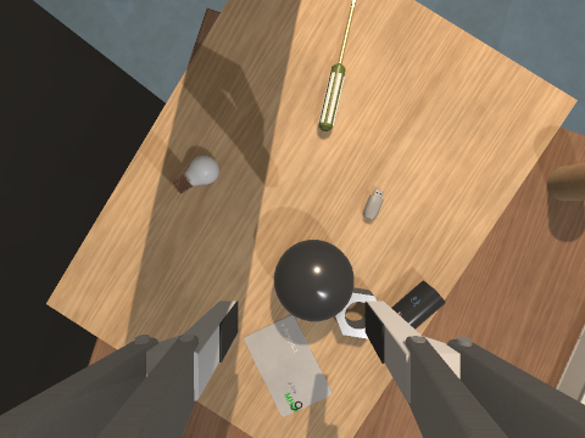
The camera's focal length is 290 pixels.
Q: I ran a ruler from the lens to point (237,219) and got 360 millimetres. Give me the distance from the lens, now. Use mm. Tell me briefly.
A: The camera sees point (237,219) at a depth of 360 millimetres.
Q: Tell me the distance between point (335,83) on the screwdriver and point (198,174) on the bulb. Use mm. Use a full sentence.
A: In the real scene, point (335,83) on the screwdriver and point (198,174) on the bulb are separated by 187 millimetres, point to point.
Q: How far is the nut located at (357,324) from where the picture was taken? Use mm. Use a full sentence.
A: The range from the camera to the nut located at (357,324) is 345 millimetres.
